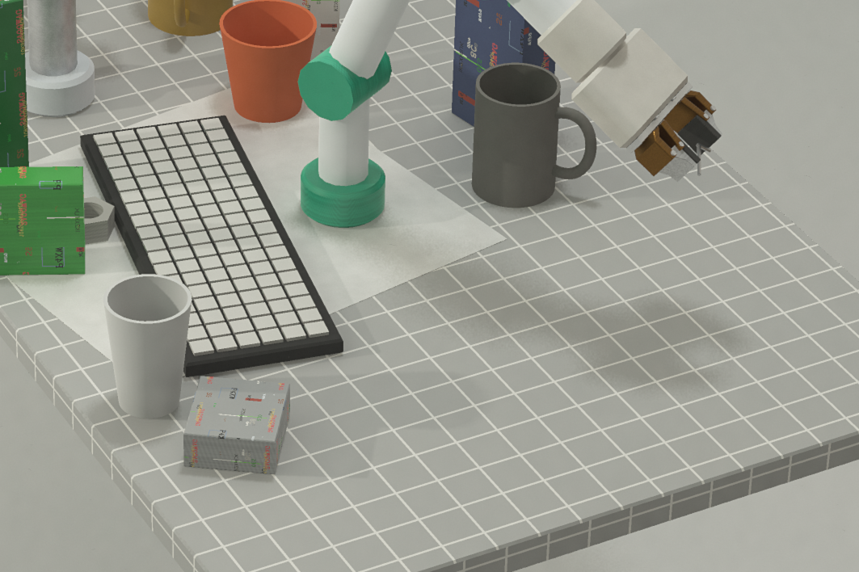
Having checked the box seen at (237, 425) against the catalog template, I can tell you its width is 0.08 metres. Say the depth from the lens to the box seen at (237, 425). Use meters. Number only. 3.09
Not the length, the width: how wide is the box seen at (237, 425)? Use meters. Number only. 0.08
